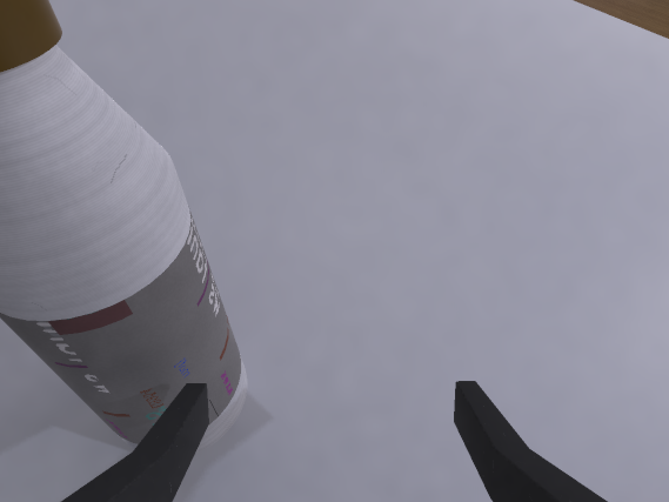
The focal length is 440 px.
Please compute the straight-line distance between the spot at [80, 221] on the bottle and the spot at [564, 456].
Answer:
175 millimetres.
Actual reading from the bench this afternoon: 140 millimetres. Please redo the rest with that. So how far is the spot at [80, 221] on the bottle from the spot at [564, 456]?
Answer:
140 millimetres.
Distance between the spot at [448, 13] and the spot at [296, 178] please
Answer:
250 millimetres.
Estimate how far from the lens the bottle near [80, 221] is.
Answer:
70 millimetres.
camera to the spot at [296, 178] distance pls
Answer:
224 millimetres.
